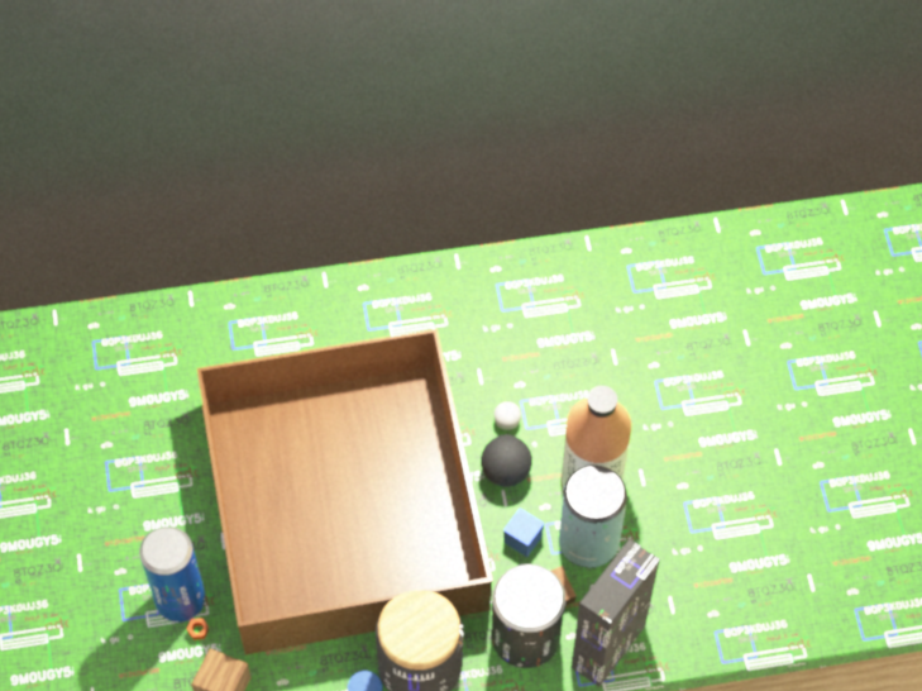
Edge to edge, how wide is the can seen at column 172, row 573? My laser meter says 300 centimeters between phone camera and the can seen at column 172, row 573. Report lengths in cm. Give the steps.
Distance = 300.0 cm (your figure)
Edge pixels: (148, 581), (197, 566)
Size in the image = √((197 − 148)² + (581 − 566)²) = 51 px
Focal length ≈ 2110 px
True size = distance × size in the image / focal length = 300.0 × 51 / 2110 = 7.3 cm
